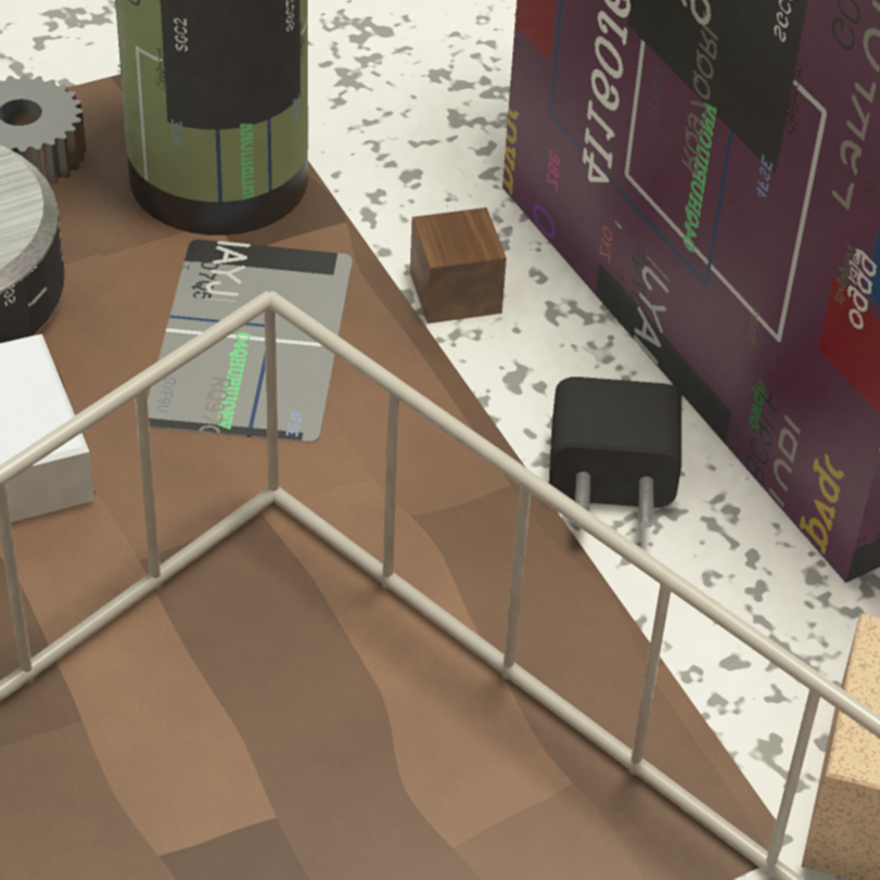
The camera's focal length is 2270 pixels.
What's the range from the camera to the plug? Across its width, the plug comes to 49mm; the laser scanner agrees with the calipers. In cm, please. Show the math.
Real span: about 4.9 cm, as given
Edge pixels: (550, 447), (681, 457)
Apparent span = sqrt((681 - 550)^2 + (457 - 447)^2) = 131 px
Distance = focal length * real span / apparent span = 2270 * 4.9 / 131 = 84.9 cm
